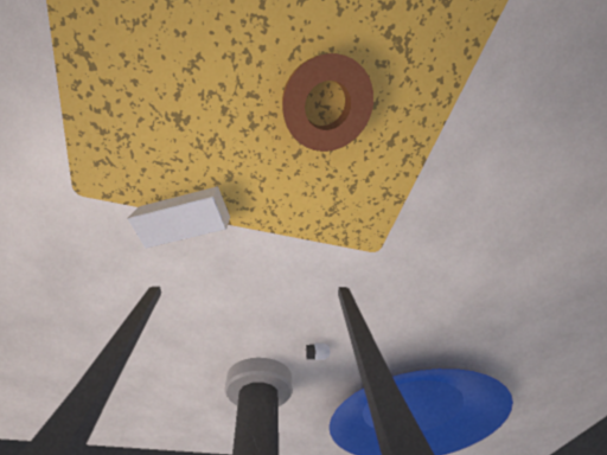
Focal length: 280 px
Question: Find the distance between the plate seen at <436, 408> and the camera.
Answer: 17.5 inches

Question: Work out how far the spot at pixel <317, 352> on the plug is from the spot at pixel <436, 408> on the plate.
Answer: 9.6 inches

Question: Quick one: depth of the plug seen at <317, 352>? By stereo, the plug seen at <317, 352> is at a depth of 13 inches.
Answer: 13 inches

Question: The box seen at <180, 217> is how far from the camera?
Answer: 8.4 inches

